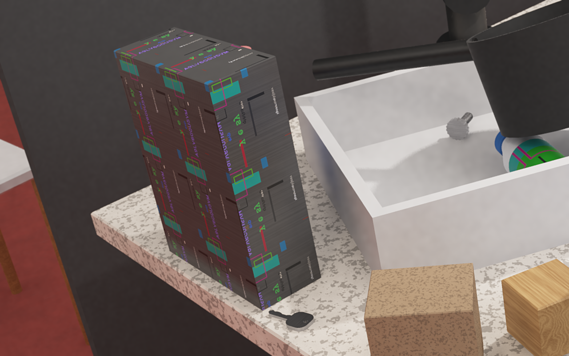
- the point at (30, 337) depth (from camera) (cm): 237.3
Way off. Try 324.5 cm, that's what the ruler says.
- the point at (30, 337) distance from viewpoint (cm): 324.5
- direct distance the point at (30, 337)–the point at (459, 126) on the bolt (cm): 215.7
